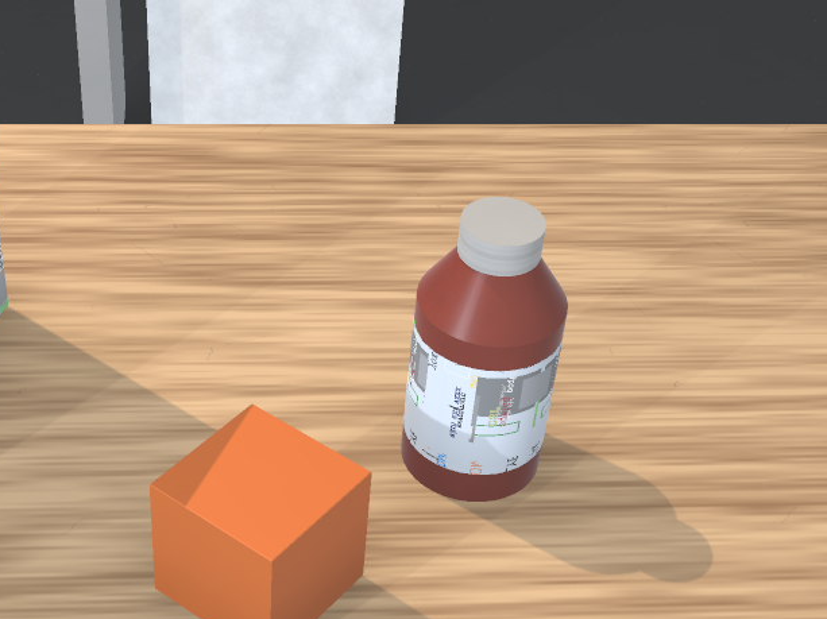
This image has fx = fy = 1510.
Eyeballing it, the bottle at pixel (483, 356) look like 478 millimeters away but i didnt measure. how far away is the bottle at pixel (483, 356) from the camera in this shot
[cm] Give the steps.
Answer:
True size ≈ 5.4 cm
Endpoints: (411, 336), (558, 362)
Size in pixels = √((558 − 411)² + (362 − 336)²) = 149 px
Depth = focal length × true size / size in pixels = 1510 × 5.4 / 149 = 54.7 cm
